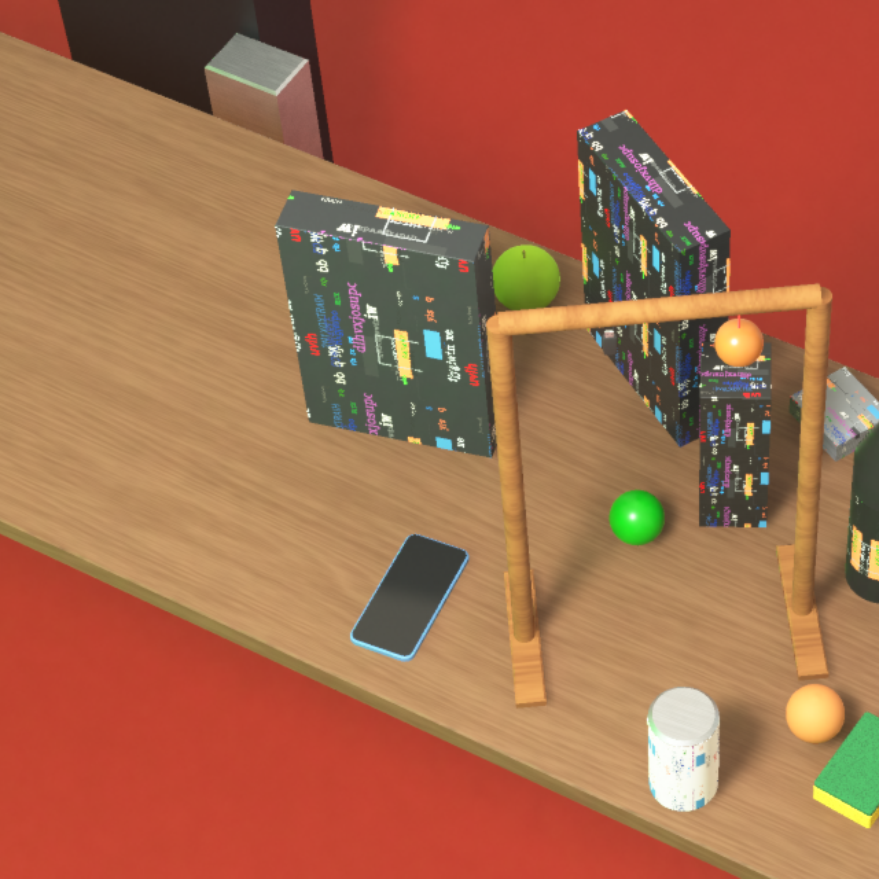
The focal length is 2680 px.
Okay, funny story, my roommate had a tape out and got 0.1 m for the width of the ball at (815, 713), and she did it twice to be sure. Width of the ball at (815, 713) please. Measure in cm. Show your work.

True span ≈ 10.0 cm (given)
So the width is 10.0 cm.
